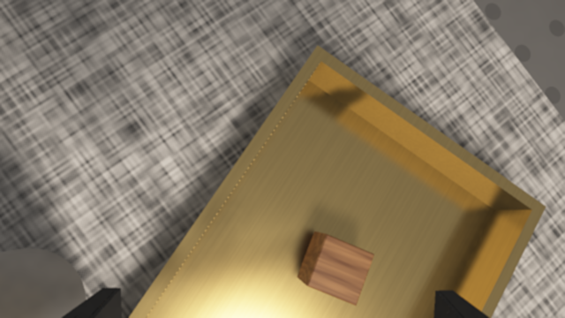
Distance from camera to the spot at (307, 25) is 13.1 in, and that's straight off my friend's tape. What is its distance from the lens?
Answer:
13.1 in.
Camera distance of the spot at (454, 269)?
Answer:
Around 12.6 in.
